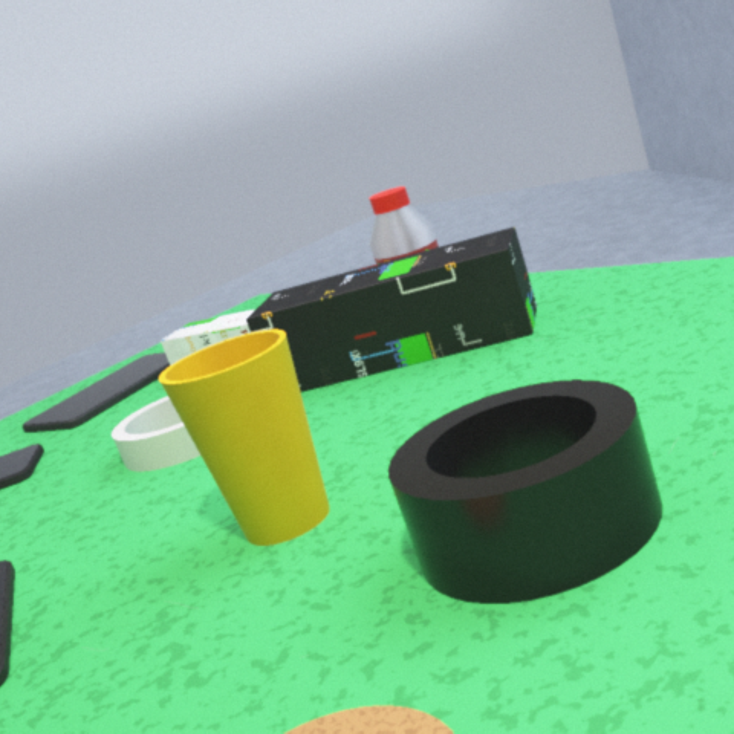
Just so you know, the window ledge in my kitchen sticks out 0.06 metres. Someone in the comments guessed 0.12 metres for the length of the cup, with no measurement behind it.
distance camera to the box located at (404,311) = 0.72 metres.
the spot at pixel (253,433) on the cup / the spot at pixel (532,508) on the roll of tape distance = 0.17 metres.
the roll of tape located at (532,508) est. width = 0.1 metres.
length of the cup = 0.11 metres.
